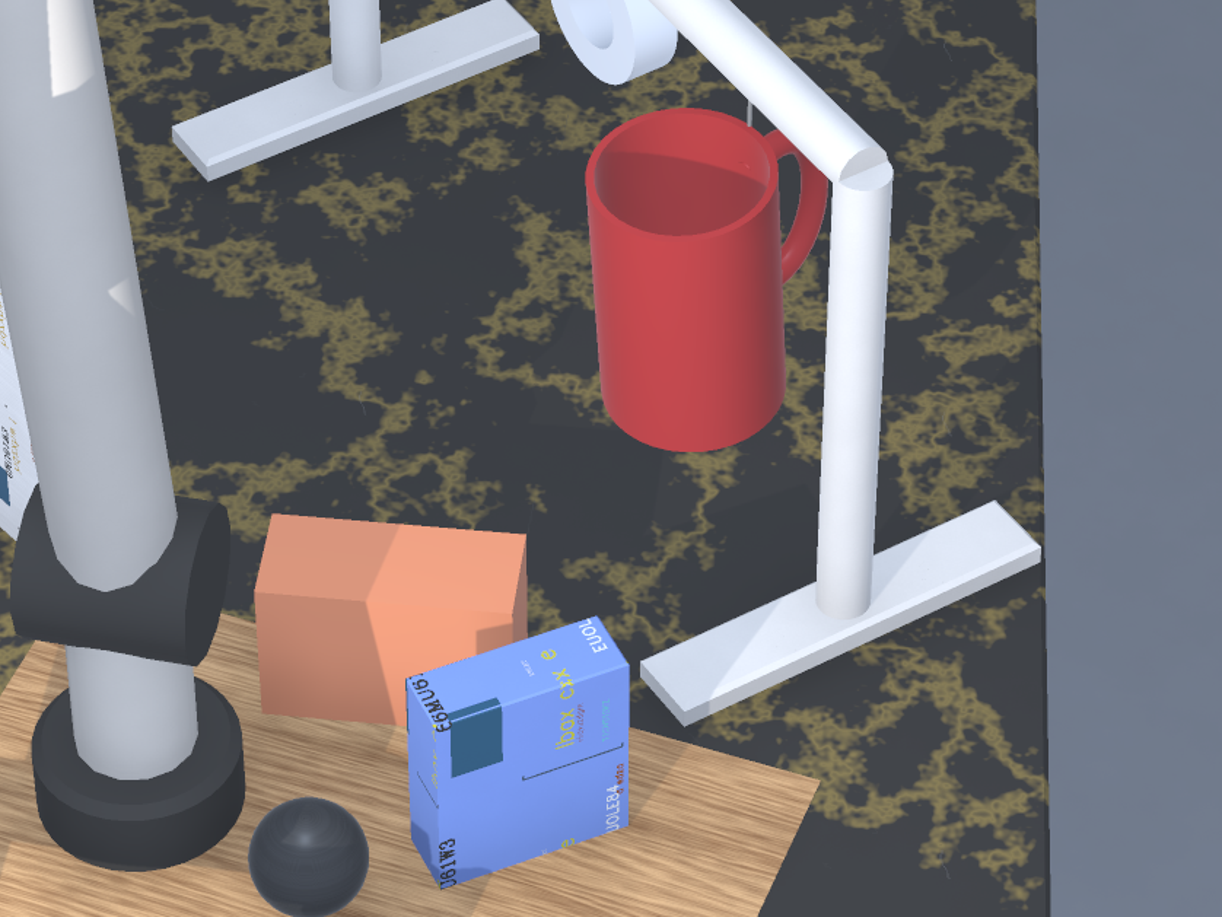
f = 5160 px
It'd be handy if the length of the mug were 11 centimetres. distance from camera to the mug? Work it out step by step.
Actual size ≈ 12.6 cm
Endpoints: (649, 444), (722, 112)
Apparent size = sqrt((722 - 649)^2 + (444 - 112)^2) = 340 px
Distance from the camera = focal length * actual size / apparent size = 5160 * 12.6 / 340 = 191.2 cm
